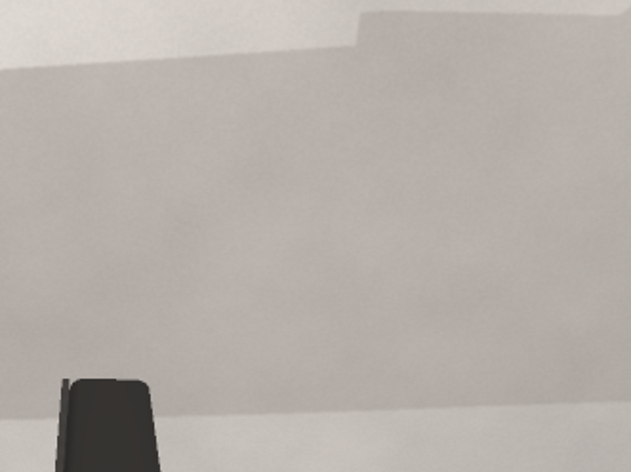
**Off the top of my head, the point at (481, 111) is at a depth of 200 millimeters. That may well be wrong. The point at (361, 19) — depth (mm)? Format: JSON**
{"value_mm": 204}

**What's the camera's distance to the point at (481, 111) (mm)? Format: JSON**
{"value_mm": 219}

